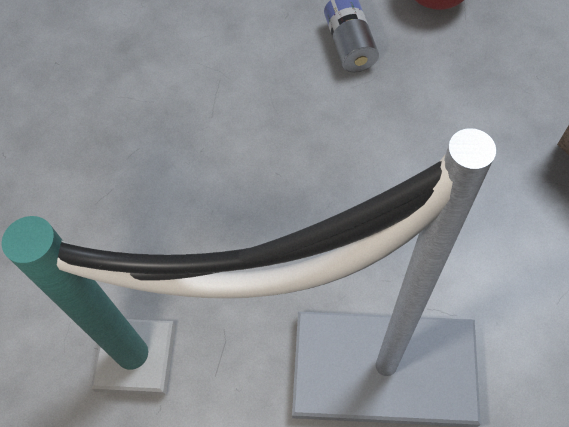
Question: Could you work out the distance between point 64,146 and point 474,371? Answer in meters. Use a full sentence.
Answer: The vector from point 64,146 to point 474,371 has a length of 0.372 metres.

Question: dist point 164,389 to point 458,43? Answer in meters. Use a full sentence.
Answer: Going straight from point 164,389 to point 458,43 covers 0.389 metres.

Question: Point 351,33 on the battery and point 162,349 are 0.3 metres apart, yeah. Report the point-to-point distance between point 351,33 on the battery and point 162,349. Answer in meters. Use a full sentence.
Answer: Taking depth into account, point 351,33 on the battery and point 162,349 are 0.3 metres apart.

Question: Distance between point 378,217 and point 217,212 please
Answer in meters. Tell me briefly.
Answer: Straight-line distance, point 378,217 to point 217,212: 0.3 metres.

